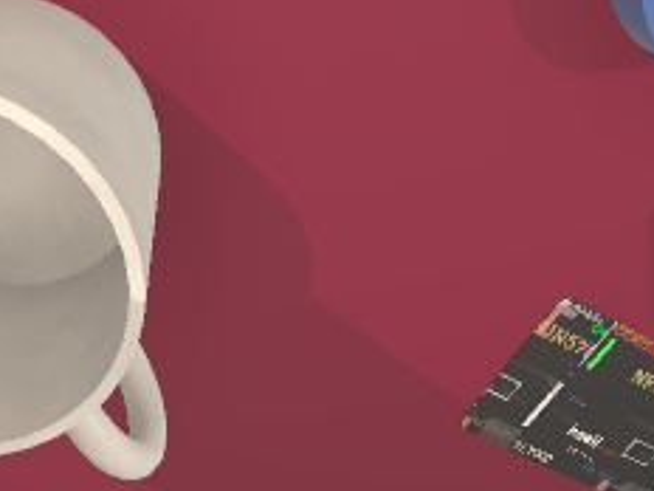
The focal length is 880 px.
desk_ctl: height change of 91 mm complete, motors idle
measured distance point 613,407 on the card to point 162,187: 161 mm
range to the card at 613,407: 293 mm
